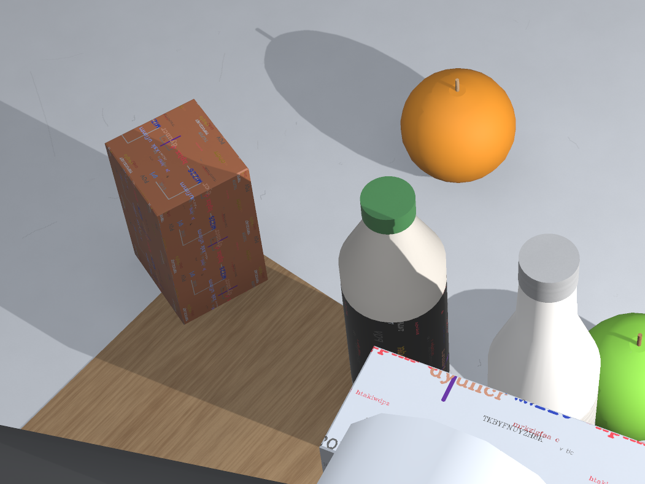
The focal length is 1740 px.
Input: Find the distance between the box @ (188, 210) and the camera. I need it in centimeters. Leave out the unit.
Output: 104.5
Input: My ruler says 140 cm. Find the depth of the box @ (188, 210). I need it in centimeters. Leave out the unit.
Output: 140
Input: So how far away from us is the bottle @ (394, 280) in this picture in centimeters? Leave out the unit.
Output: 128.5
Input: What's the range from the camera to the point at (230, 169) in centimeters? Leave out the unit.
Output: 140.5
